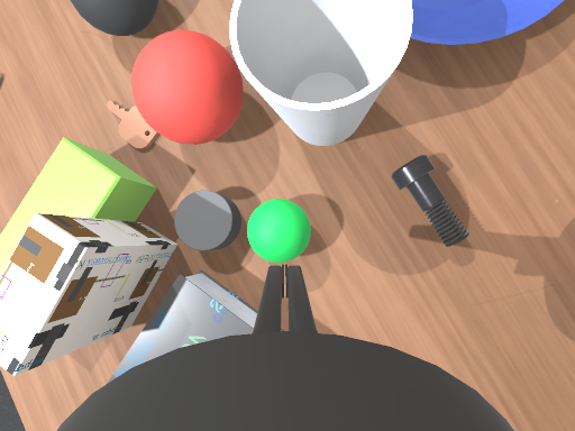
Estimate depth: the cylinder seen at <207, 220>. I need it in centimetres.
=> approximately 22.7 centimetres
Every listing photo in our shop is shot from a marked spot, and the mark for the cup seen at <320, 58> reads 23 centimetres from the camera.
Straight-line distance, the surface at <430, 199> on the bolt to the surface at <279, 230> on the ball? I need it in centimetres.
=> approximately 9.3 centimetres
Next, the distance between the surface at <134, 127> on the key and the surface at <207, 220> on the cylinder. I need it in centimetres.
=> approximately 9.6 centimetres
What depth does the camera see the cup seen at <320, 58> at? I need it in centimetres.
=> 23 centimetres
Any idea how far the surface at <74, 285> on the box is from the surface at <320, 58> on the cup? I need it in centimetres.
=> approximately 19.1 centimetres
